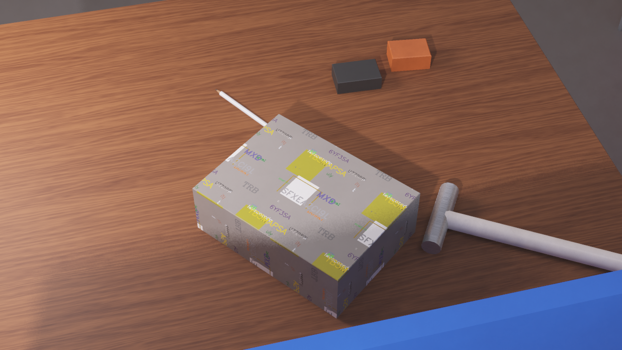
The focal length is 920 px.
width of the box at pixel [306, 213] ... 0.255 m
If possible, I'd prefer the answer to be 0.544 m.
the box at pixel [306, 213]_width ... 0.255 m
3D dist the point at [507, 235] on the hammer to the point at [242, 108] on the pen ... 0.453 m
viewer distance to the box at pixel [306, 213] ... 1.187 m
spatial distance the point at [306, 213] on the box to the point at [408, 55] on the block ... 0.409 m
